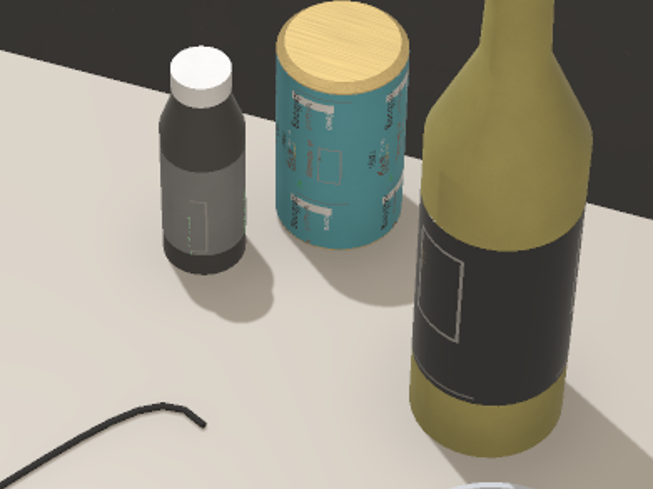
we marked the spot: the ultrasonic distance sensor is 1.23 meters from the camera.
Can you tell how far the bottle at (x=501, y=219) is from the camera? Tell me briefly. Close to 1.37 meters.
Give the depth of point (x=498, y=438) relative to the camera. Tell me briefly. Approximately 1.48 meters.
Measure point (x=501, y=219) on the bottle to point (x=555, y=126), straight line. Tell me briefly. The distance is about 0.05 meters.
